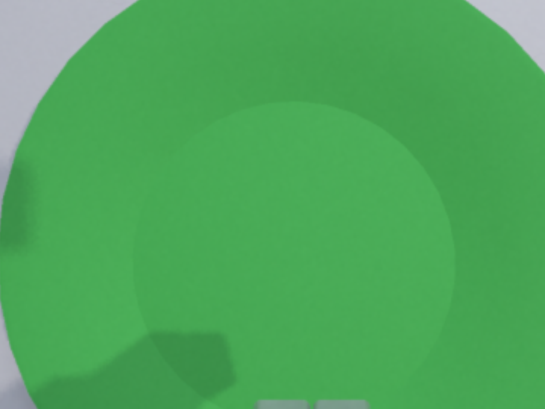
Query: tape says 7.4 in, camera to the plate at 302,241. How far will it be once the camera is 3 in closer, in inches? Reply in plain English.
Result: It works out to 4.4 in.
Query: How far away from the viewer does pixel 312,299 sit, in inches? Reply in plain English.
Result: 7.3 in.
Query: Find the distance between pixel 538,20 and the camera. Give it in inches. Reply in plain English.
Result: The camera is 7.2 in from pixel 538,20.
